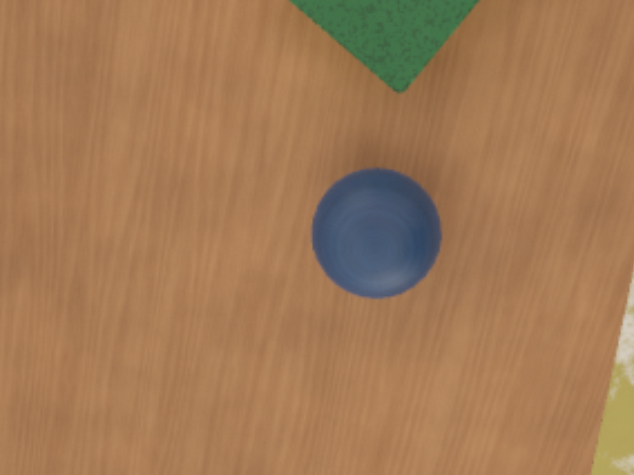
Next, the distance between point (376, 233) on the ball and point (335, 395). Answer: 115 mm
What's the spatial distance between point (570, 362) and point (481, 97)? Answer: 138 mm
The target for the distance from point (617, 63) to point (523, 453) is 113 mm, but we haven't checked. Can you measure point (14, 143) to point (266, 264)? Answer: 126 mm
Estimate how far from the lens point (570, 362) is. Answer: 395 mm
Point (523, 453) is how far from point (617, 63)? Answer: 197 mm
